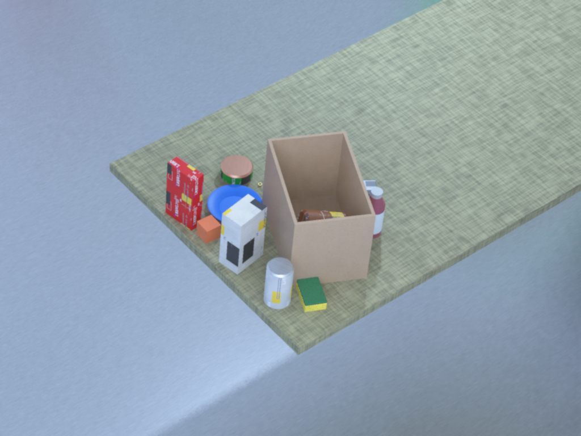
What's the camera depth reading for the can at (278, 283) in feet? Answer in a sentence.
The z-distance from the camera to the can at (278, 283) is 15ft.
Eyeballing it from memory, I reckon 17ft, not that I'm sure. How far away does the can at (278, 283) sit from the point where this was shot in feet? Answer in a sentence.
The range from the camera to the can at (278, 283) is 15ft.
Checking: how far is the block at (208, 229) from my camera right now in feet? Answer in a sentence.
The camera depth at the block at (208, 229) is 16ft.
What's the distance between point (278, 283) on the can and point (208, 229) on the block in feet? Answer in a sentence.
Point (278, 283) on the can and point (208, 229) on the block are 1ft apart.
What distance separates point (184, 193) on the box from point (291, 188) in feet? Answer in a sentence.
From point (184, 193) on the box to point (291, 188) it is 1ft.
